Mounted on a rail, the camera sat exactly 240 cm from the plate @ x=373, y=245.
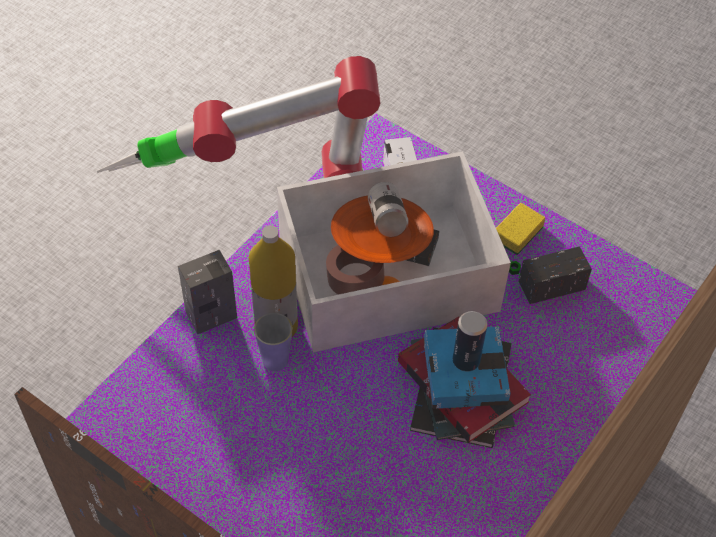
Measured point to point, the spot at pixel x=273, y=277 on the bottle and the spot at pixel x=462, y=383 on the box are 41 cm apart.
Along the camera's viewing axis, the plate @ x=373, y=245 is 240 cm out.
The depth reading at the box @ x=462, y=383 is 224 cm.
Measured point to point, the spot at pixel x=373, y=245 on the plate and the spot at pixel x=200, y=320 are 38 cm apart.
